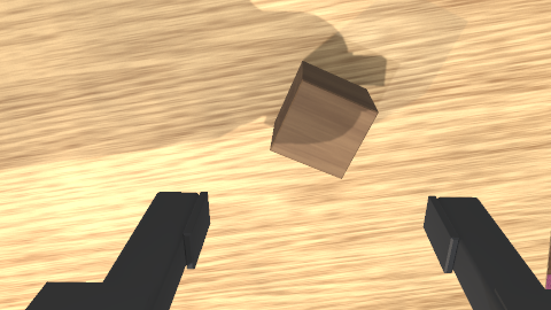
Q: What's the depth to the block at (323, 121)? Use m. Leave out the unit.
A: 0.234
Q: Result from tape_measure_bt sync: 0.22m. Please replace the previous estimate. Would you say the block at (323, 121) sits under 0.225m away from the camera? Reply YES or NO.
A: YES.
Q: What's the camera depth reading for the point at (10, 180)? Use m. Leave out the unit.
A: 0.303
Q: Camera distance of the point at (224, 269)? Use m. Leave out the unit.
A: 0.329
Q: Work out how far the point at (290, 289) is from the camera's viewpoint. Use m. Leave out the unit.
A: 0.335
